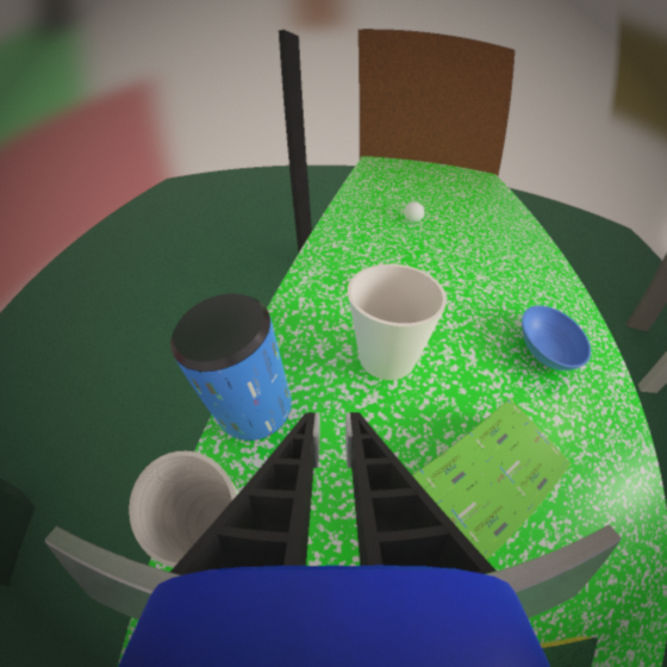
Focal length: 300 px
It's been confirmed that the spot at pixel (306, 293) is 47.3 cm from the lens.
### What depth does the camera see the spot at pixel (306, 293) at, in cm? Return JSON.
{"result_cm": 47.3}

